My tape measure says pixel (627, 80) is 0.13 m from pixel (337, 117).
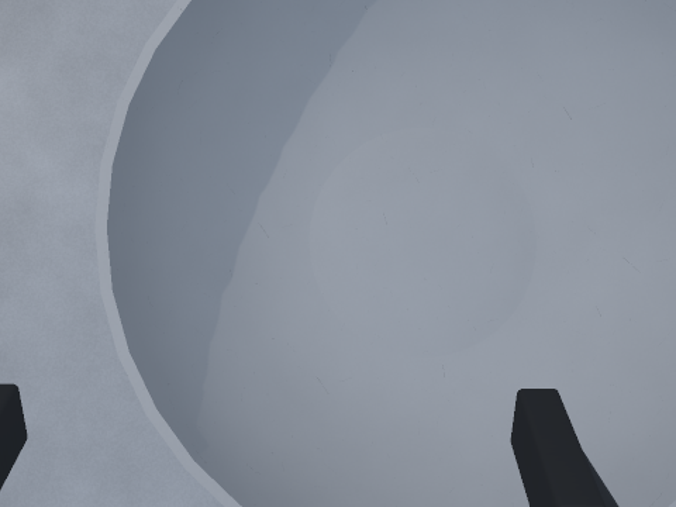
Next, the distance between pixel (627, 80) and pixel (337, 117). The distance from pixel (627, 80) to pixel (337, 117) is 0.13 m.
